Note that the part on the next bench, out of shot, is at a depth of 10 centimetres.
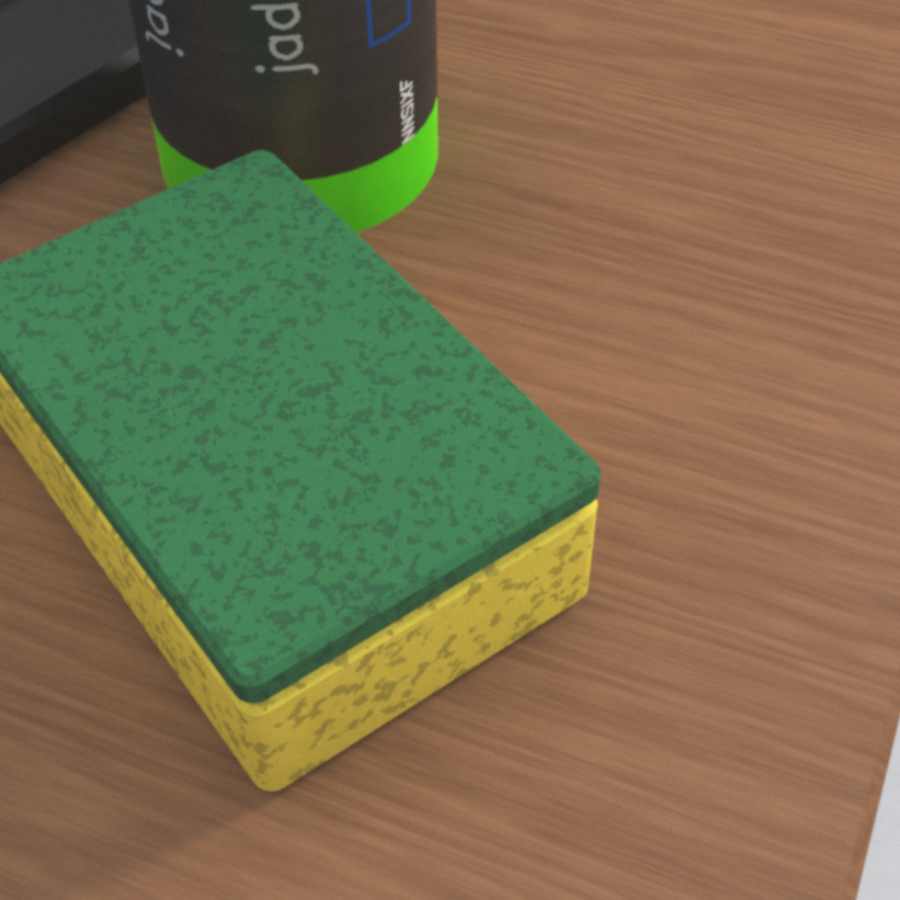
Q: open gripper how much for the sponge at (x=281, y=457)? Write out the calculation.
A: Distance from the camera ≈ 22.1 cm
Endpoints: (98, 562), (444, 317)
Apparent size = √((444 − 98)² + (562 − 317)²) = 424 px
Focal length ≈ 1470 px
True size = distance from the camera × apparent size ÷ focal length = 22.1 × 424 ÷ 1470 = 6.4 cm
